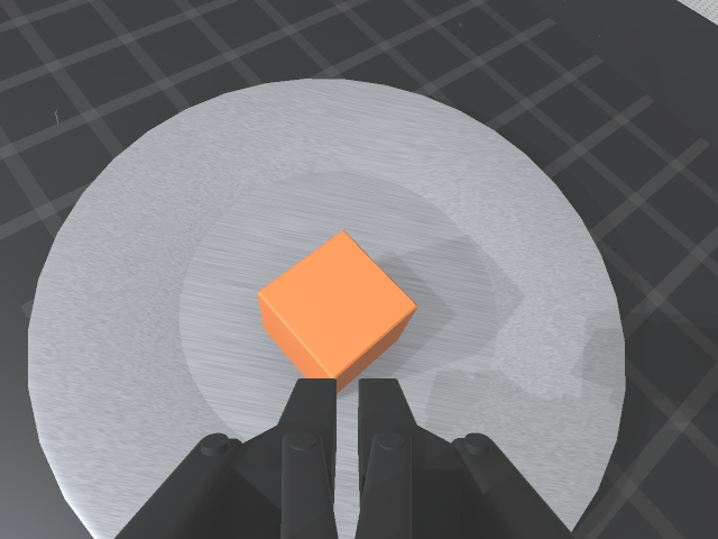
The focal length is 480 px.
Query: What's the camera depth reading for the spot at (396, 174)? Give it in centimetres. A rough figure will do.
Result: 25
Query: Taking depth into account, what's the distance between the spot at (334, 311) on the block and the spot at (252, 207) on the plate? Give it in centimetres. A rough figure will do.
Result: 9
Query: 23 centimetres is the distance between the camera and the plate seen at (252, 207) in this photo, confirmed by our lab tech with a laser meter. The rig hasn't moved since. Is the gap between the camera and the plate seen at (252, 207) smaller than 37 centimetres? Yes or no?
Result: Yes.
